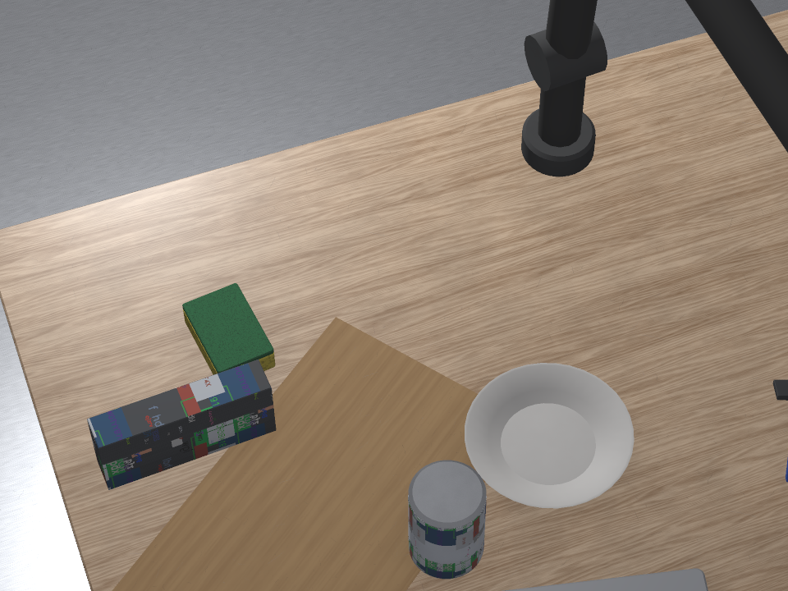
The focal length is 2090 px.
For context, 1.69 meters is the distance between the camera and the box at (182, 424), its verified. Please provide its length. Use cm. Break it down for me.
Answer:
Depth ≈ 169.0 cm (as stated)
Opposite edges: (96, 455), (272, 392)
Size in pixels = sqrt((272 - 96)^2 + (455 - 392)^2) = 187 px
Real size = depth * size in pixels / focal length = 169.0 * 187 / 2090 = 15.1 cm
